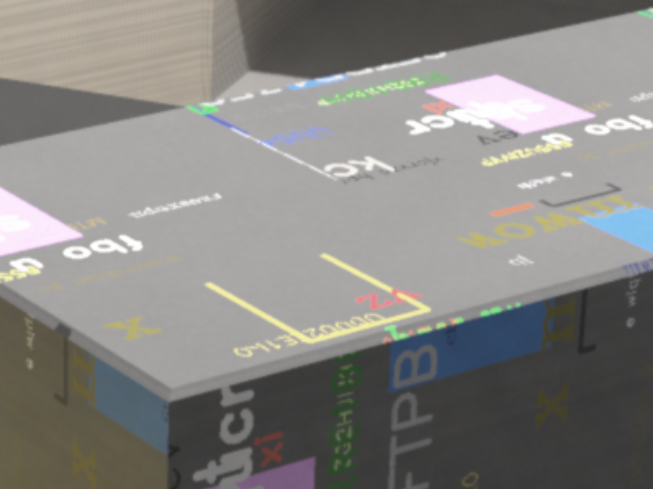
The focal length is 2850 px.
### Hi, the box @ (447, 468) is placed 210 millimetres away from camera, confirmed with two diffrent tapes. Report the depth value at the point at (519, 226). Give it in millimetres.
222

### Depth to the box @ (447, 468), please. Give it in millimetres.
210

